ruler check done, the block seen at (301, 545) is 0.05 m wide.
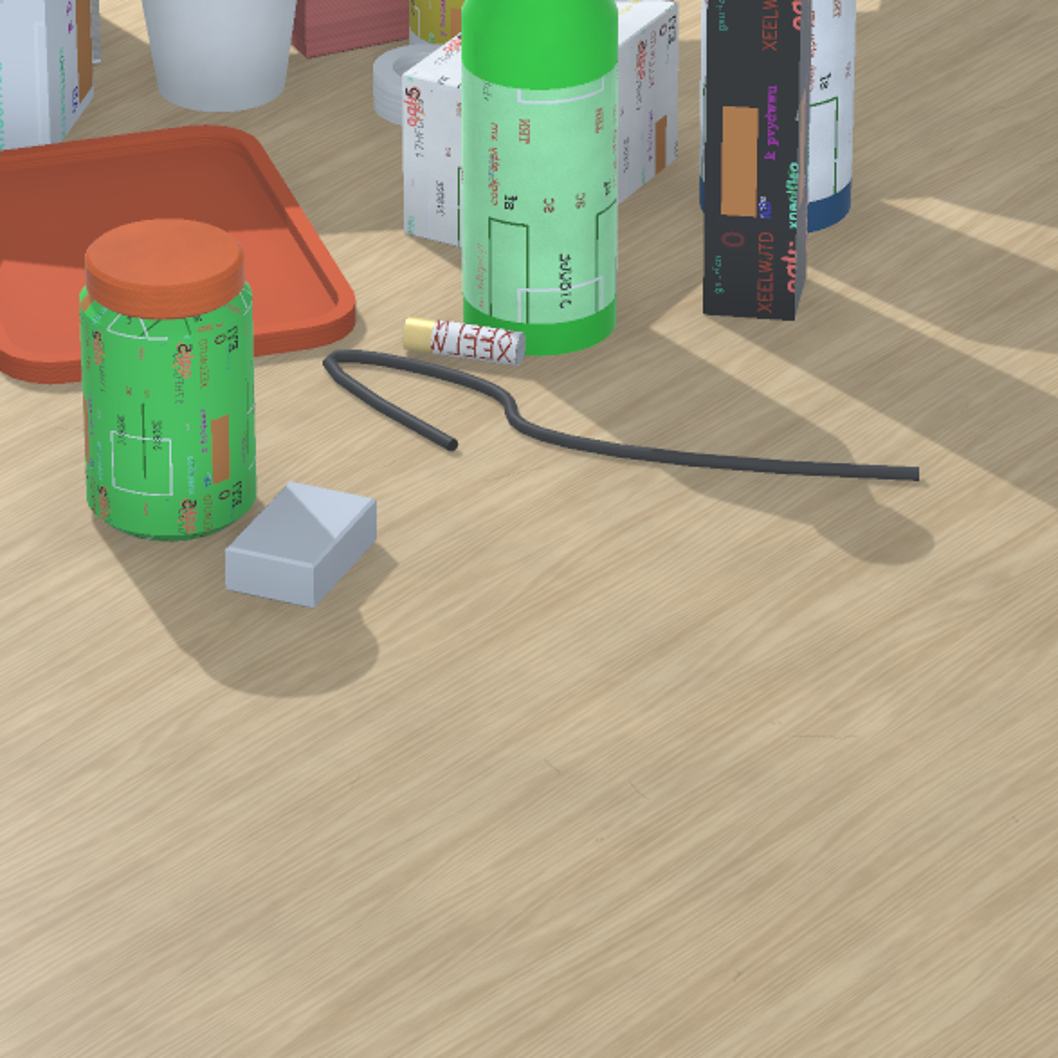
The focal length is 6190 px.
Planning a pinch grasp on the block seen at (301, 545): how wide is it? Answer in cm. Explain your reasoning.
Actual size = 5.0 cm (as stated)
There's nothing to calculate: the width is 5.0 cm.
